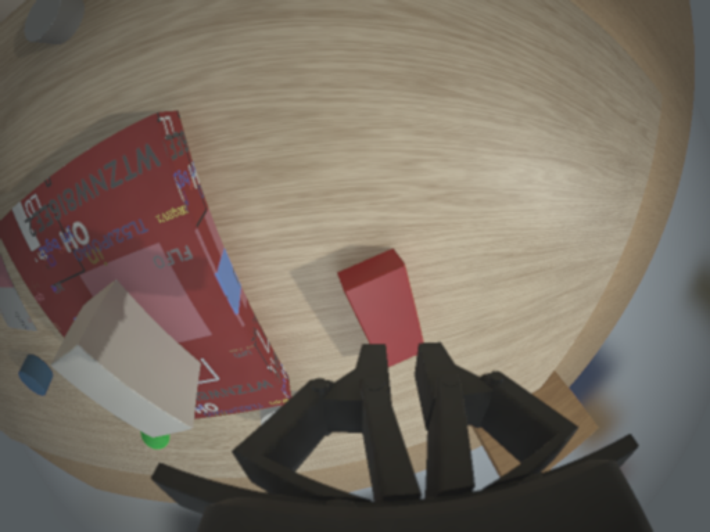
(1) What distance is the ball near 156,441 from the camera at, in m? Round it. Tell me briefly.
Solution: The depth of the ball near 156,441 is 0.18 meters.
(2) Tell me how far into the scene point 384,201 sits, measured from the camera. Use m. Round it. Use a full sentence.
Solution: Relative to the camera, point 384,201 sits at a depth of 0.15 meters.
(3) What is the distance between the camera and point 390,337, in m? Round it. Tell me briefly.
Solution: The depth of point 390,337 is 0.18 meters.
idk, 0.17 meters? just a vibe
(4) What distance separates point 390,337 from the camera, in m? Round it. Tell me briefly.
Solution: The camera depth at point 390,337 is 0.18 meters.
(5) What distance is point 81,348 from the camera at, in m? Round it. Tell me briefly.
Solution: The depth of point 81,348 is 0.06 meters.
